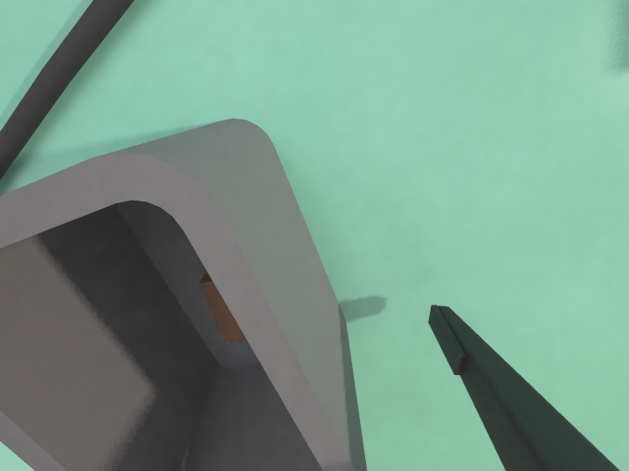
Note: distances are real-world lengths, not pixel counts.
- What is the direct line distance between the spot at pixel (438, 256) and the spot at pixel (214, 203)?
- 92 mm
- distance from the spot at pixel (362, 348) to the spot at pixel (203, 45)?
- 118 mm
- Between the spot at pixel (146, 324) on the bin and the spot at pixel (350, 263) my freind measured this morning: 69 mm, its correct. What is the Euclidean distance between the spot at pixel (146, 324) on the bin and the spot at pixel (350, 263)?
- 69 mm
